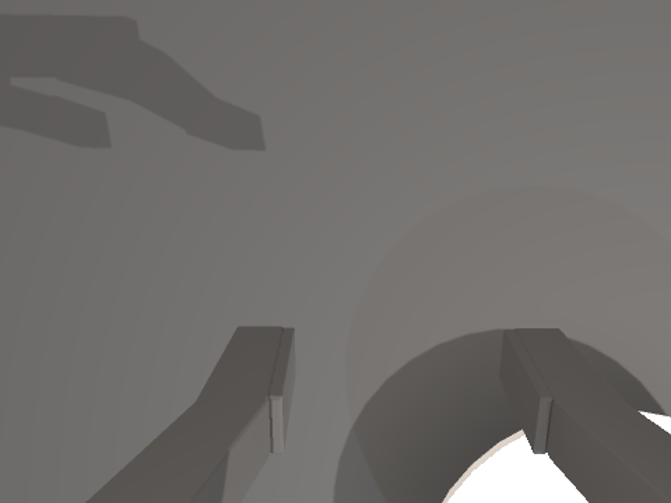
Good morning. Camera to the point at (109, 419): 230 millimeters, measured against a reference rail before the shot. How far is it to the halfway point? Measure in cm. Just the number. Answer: 11.5
